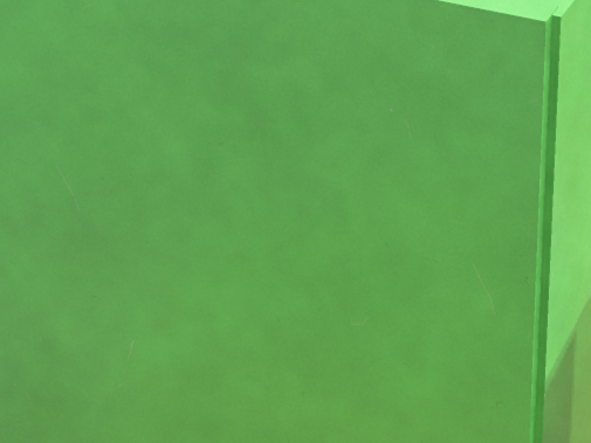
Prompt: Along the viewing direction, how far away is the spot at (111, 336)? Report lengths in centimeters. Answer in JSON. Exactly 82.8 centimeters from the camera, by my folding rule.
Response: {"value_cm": 82.8}

